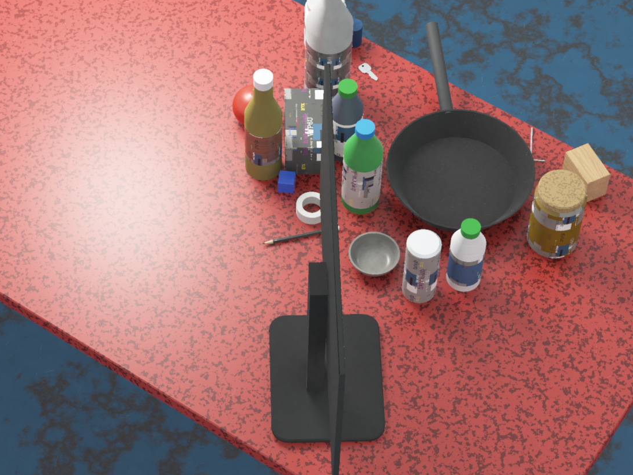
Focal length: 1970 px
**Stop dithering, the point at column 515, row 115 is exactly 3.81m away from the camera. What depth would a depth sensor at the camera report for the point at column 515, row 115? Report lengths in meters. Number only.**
3.81

